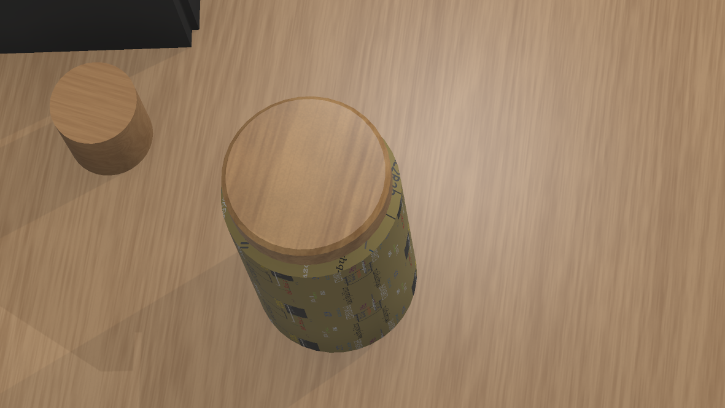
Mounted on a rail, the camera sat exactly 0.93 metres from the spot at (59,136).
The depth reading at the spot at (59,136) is 0.93 metres.
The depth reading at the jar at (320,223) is 0.76 metres.
